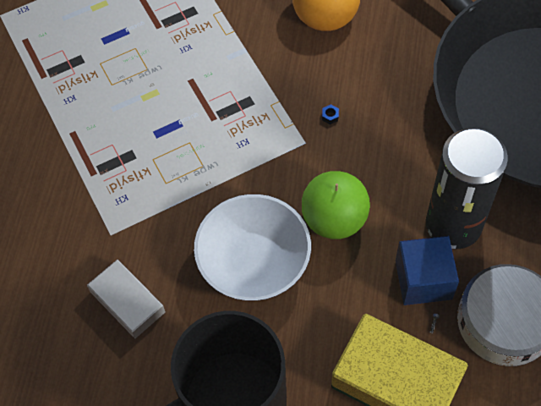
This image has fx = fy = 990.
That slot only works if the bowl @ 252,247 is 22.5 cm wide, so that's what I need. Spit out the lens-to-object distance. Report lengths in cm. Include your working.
Real span ≈ 10.4 cm
Edge pixels: (194, 247), (310, 247)
Apparent span = 310 − 194 = 116 px
Distance = focal length × real span ÷ apparent span = 990 × 10.4 ÷ 116 = 88.8 cm
